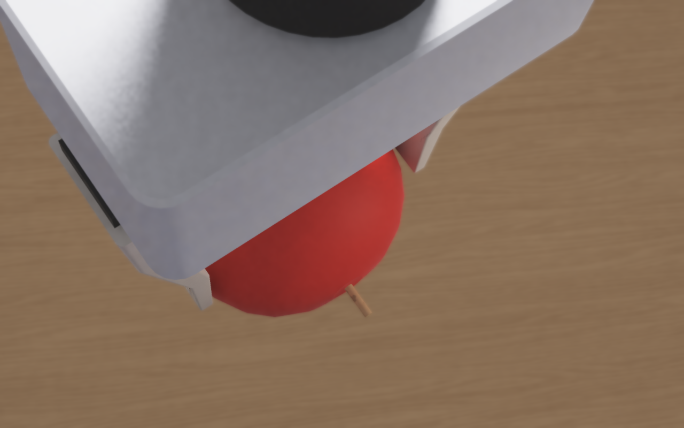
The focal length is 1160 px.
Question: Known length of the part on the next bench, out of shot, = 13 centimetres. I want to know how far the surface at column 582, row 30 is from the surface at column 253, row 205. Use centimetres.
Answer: Approximately 190 centimetres

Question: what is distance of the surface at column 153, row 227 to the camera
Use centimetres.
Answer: Approximately 19 centimetres

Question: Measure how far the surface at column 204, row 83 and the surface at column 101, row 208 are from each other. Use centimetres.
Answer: Approximately 5 centimetres

